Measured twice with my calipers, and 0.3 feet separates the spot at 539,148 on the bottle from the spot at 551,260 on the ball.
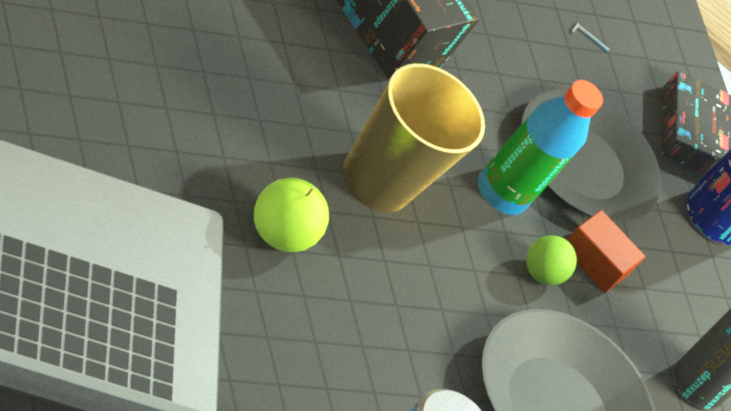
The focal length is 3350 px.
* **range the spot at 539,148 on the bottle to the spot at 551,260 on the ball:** 0.3 feet
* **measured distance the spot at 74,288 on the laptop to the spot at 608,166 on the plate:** 1.9 feet
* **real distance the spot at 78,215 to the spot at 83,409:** 0.6 feet
